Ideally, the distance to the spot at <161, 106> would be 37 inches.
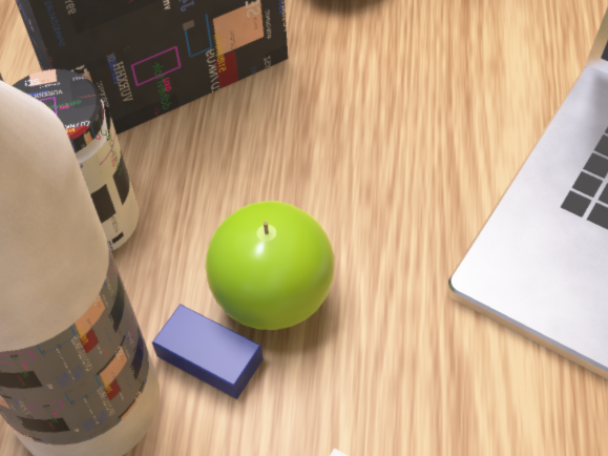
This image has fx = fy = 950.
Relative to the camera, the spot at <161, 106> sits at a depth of 27 inches.
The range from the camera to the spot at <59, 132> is 15 inches.
